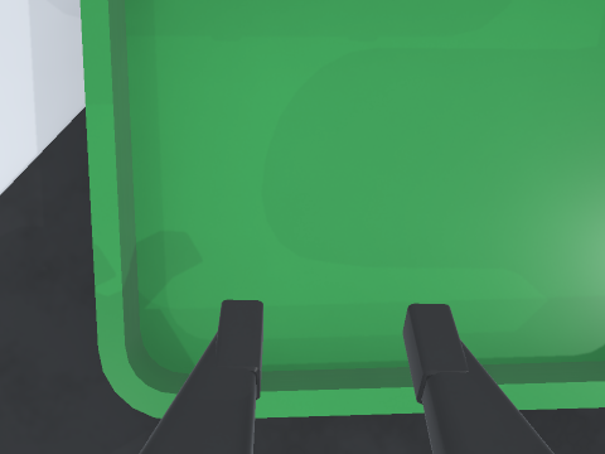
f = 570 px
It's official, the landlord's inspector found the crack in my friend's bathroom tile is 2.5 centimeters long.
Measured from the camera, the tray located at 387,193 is 16.2 centimeters away.
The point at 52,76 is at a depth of 15.9 centimeters.
